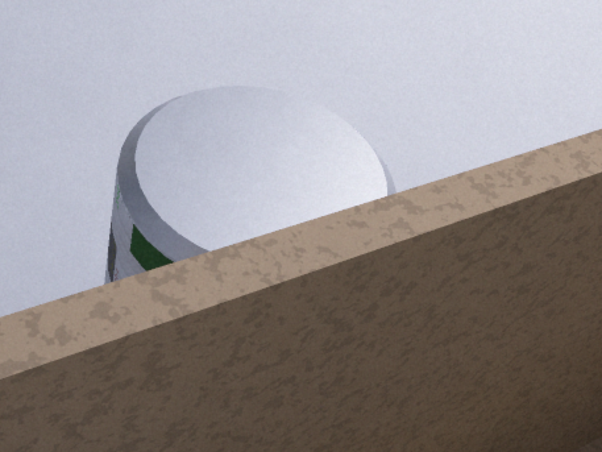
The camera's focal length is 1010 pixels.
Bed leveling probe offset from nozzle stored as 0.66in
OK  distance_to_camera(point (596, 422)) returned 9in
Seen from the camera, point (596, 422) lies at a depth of 9in.
